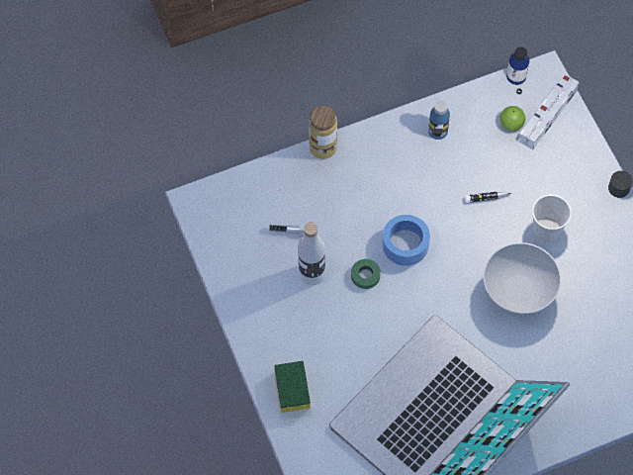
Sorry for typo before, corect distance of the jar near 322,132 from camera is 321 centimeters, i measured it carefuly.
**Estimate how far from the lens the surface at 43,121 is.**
About 424 centimeters

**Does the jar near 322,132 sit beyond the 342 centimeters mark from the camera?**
No

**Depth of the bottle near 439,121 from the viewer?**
About 326 centimeters

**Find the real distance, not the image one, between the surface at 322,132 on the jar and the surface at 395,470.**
About 68 centimeters

